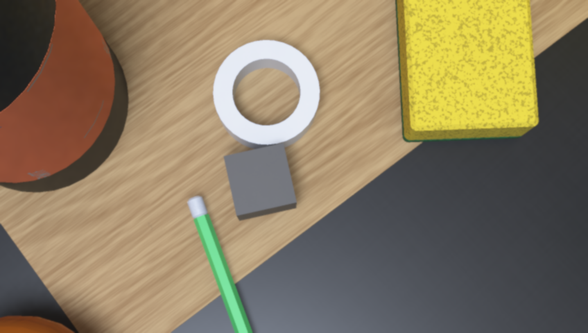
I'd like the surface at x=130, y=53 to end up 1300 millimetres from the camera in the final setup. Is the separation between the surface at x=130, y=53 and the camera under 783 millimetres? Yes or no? Yes
